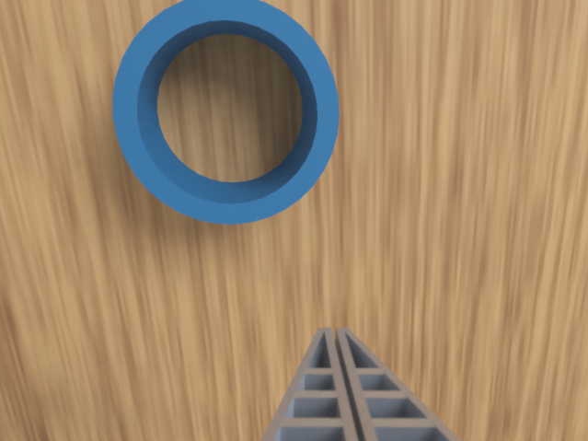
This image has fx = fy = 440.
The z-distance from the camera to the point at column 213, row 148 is 9.4 inches.
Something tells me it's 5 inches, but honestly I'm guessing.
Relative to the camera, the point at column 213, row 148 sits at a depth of 9.4 inches.
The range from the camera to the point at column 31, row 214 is 9.4 inches.
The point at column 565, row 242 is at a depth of 11.1 inches.
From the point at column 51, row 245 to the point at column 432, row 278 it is 8.8 inches.
